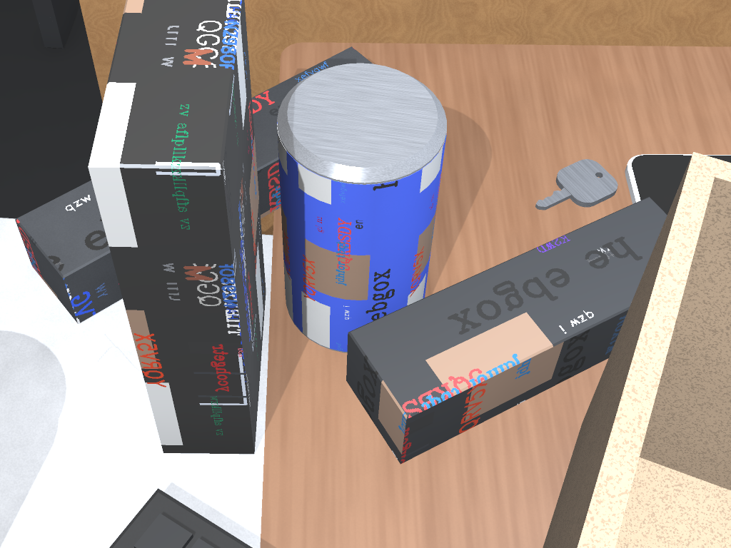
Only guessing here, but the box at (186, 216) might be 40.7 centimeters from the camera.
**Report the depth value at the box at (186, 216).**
30.9 centimeters

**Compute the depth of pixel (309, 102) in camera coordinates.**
39 centimeters

